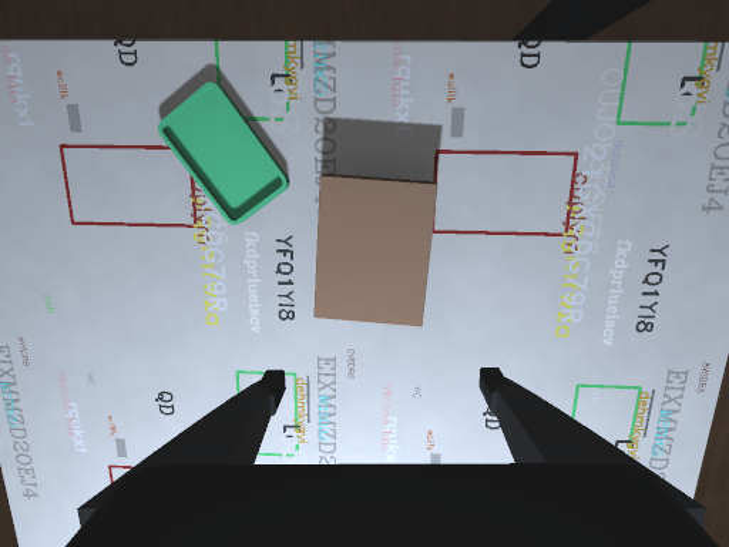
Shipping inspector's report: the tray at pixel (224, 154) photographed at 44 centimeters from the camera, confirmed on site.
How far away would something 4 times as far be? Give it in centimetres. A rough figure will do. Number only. 176
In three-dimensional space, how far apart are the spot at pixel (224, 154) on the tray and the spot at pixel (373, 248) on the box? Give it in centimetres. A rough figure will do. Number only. 18
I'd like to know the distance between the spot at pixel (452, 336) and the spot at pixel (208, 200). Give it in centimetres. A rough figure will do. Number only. 29
